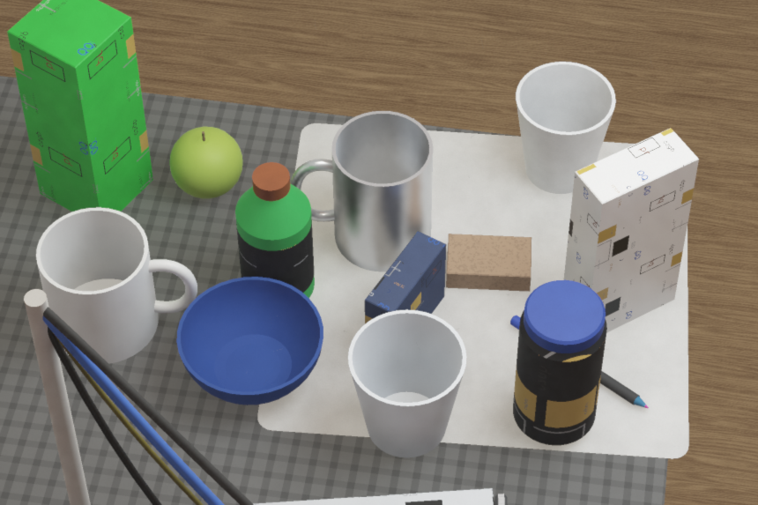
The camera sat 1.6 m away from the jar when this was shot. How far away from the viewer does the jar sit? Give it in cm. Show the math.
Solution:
Distance ≈ 160.0 cm (as stated)
So the depth is 160.0 cm.
